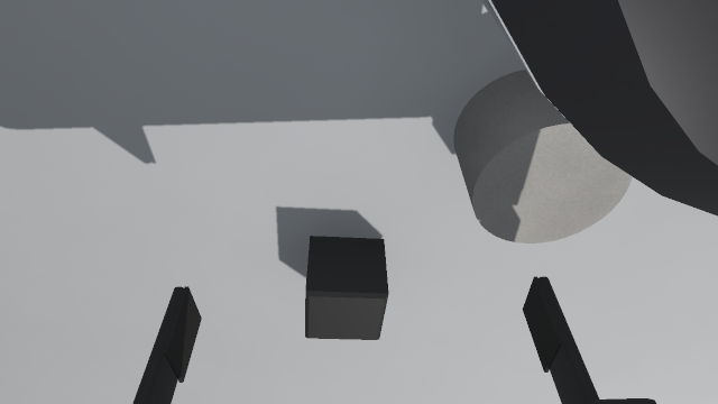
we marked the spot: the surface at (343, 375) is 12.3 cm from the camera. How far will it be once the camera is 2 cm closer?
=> 10.3 cm
